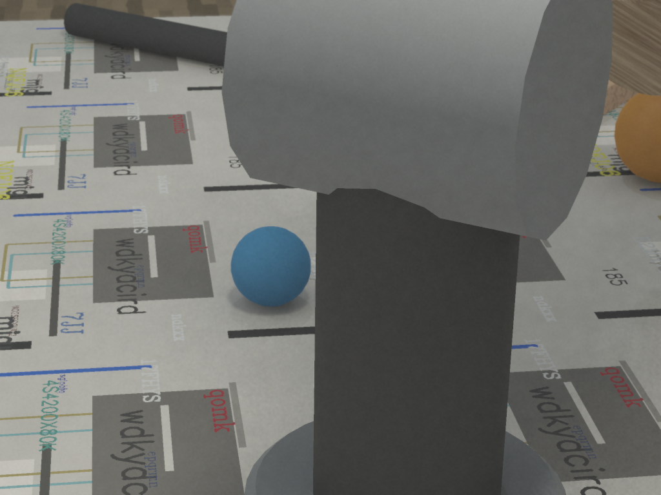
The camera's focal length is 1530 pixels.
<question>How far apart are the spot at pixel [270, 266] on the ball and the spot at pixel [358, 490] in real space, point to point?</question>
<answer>Looks like 9 inches.</answer>
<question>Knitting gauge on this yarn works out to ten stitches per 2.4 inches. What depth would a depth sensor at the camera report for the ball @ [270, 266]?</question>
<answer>29 inches, roughly.</answer>
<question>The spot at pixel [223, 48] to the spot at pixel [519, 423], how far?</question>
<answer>Roughly 19.9 inches in a straight line.</answer>
